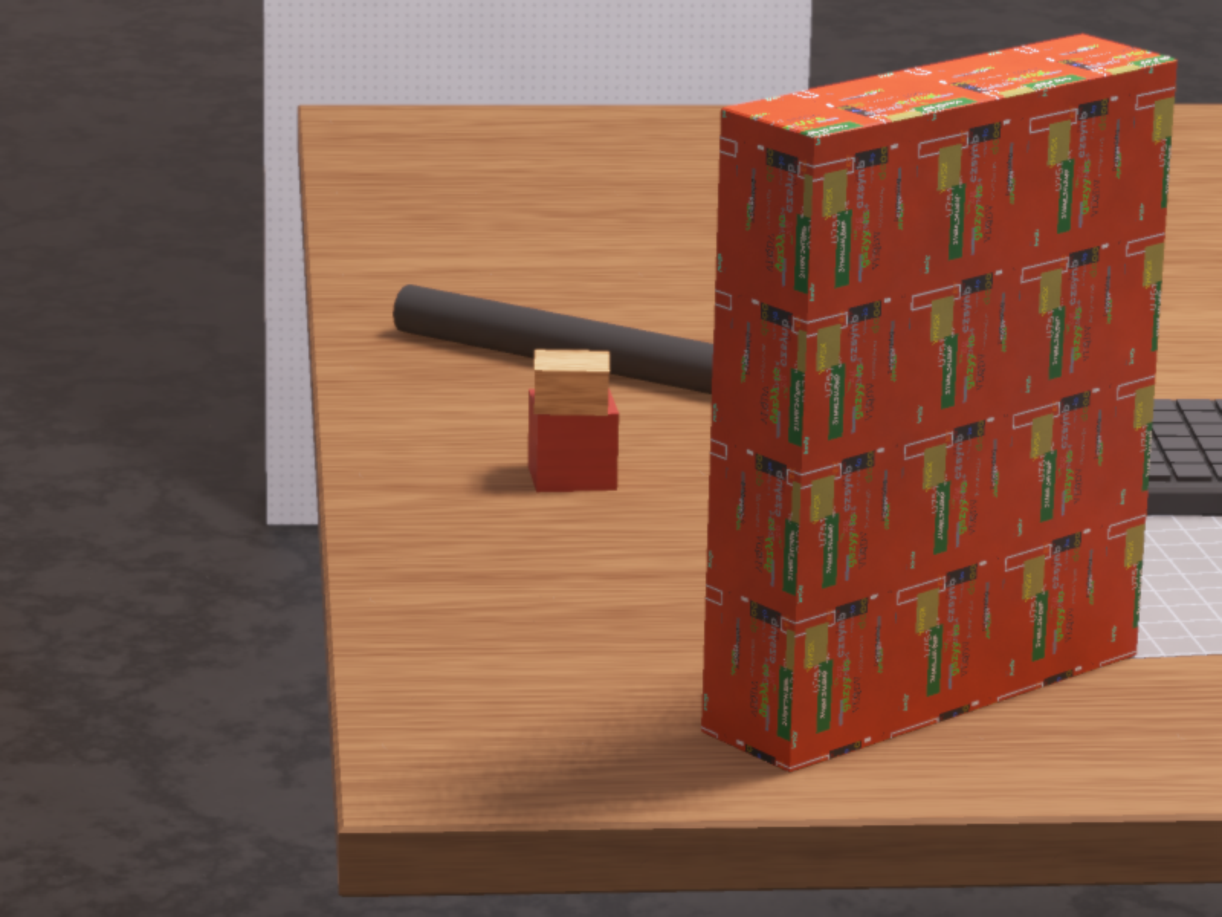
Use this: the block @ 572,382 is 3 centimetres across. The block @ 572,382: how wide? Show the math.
Actual size ~ 3.0 cm (given)
Answer: 3.0 cm
